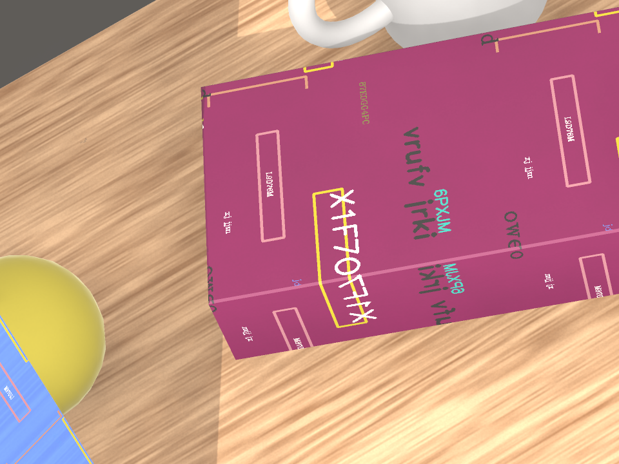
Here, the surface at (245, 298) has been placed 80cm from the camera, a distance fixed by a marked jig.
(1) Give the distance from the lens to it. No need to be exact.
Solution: 80cm
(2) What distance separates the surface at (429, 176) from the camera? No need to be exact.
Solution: 81cm
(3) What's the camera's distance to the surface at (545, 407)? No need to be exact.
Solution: 79cm
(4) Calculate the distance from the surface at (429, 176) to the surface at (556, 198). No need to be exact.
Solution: 5cm
